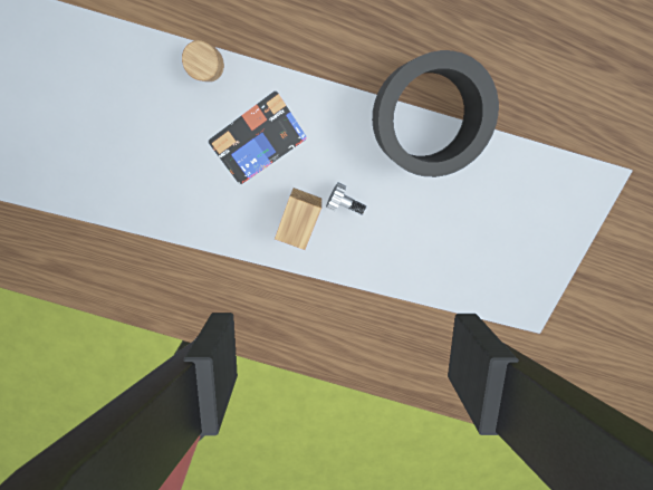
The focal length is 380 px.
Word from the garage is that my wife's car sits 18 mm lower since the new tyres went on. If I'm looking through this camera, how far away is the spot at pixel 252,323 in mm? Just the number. 455
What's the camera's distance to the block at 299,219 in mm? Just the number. 363
